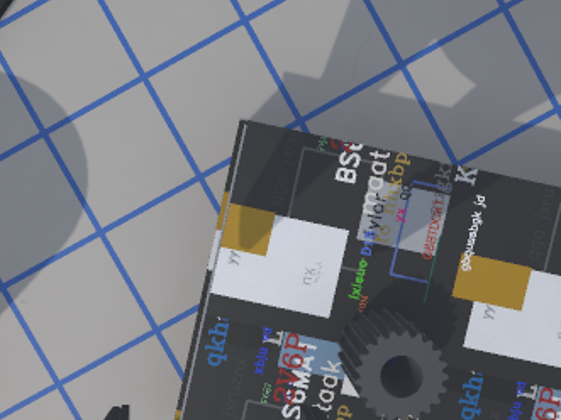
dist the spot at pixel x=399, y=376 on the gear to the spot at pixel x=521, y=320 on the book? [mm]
45 mm.
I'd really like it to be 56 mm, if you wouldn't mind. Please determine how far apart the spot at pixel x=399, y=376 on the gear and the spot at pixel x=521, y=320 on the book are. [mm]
45 mm.
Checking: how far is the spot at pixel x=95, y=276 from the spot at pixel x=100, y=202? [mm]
28 mm.
